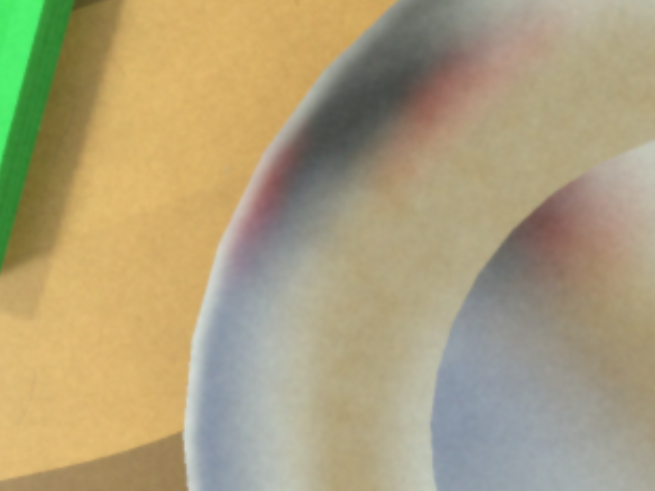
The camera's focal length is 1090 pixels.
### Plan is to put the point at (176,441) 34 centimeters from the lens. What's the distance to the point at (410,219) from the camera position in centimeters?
20 centimeters

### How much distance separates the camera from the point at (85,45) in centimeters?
21.2 centimeters

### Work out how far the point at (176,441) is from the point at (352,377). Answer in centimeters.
4.1 centimeters

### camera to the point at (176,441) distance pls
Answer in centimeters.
22.4 centimeters

